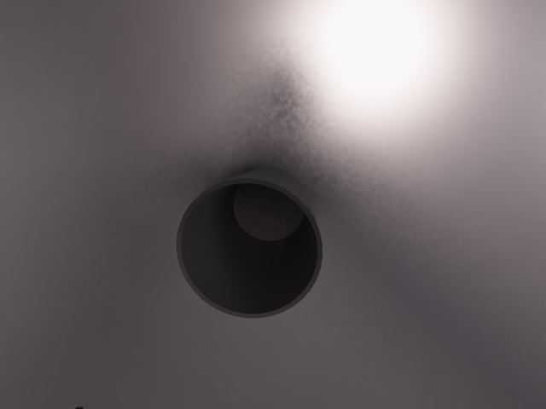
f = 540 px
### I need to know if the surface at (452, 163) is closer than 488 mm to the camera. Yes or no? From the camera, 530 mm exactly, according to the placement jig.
No

